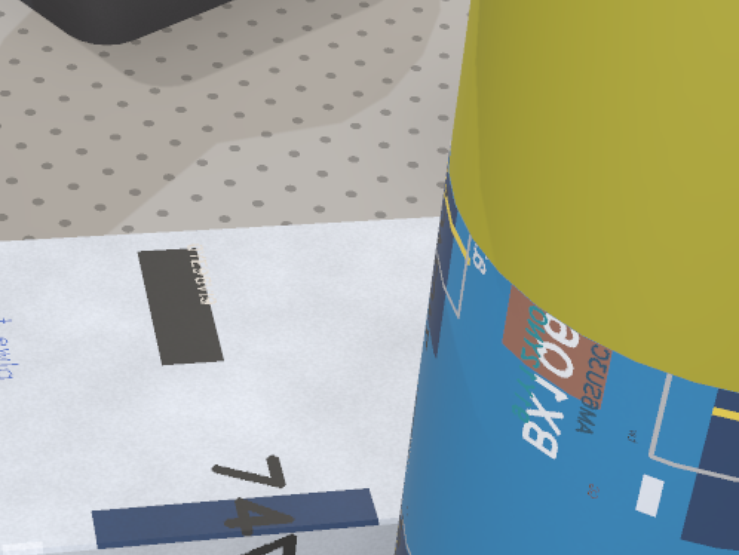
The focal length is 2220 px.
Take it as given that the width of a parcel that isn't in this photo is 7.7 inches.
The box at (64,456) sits 16.7 inches from the camera.
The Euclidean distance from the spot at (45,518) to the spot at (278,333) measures 2.8 inches.
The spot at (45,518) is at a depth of 16.1 inches.
